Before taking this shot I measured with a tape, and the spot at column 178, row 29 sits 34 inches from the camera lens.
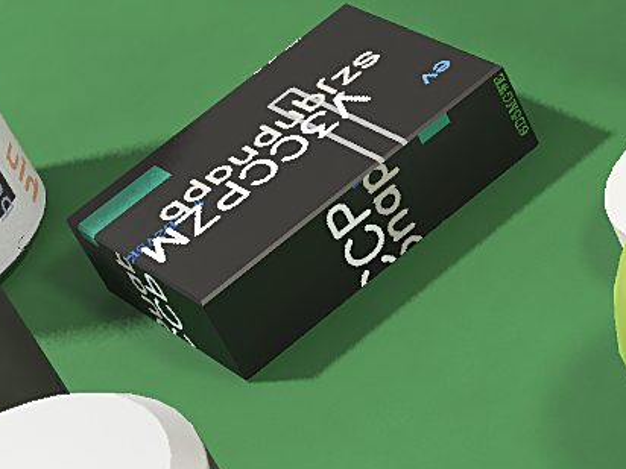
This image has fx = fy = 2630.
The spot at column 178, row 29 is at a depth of 34 inches.
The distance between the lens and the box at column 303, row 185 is 28 inches.
